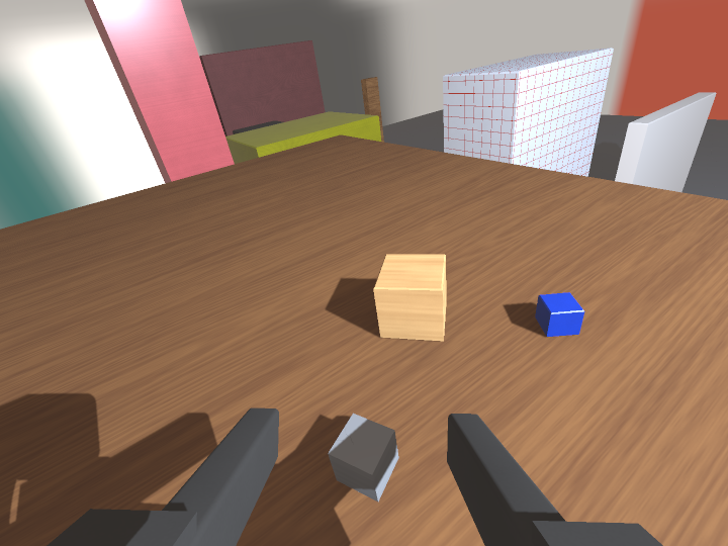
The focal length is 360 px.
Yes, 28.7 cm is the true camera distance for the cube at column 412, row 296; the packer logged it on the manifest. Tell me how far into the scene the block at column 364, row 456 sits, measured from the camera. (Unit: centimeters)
Approximately 19.9 cm

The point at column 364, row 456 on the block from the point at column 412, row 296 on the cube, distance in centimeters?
Approximately 12.7 cm

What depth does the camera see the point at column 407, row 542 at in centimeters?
Approximately 18.7 cm

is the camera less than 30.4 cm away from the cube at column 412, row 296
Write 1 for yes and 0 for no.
1

